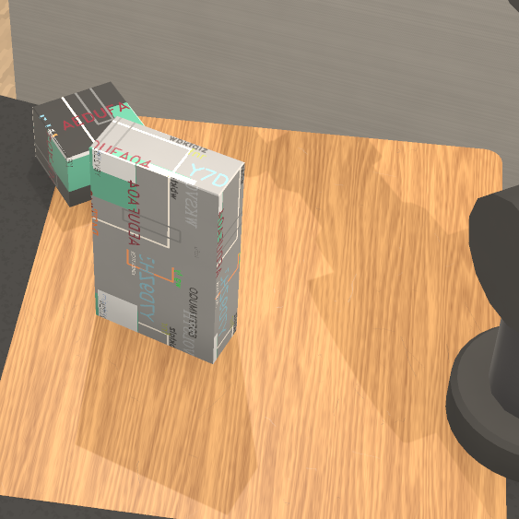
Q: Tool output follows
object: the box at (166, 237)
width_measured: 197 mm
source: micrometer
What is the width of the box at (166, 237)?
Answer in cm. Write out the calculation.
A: Actual span ≈ 19.7 cm (your figure)
Answer: 19.7 cm
